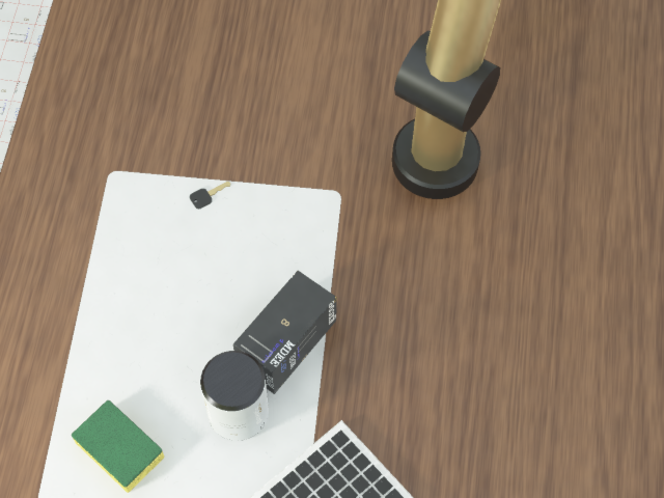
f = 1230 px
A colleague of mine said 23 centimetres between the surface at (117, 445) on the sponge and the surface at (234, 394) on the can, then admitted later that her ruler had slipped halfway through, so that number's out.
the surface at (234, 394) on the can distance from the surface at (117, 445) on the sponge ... 17 centimetres
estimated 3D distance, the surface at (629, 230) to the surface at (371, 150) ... 36 centimetres
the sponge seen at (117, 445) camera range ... 145 centimetres
